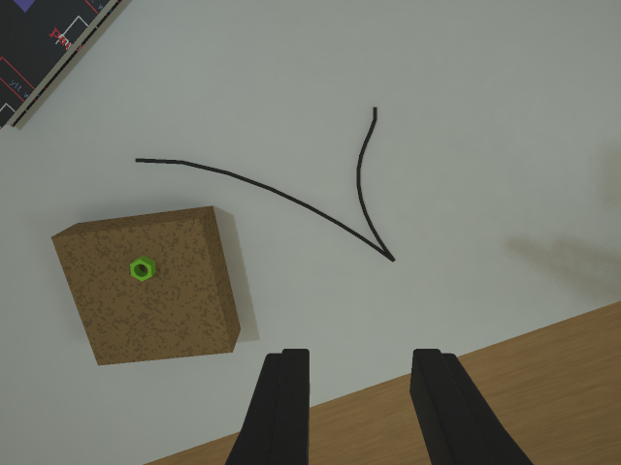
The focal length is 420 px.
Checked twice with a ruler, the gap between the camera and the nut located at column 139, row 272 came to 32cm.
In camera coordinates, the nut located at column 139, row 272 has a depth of 32cm.
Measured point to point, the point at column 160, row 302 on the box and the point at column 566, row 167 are 33cm apart.
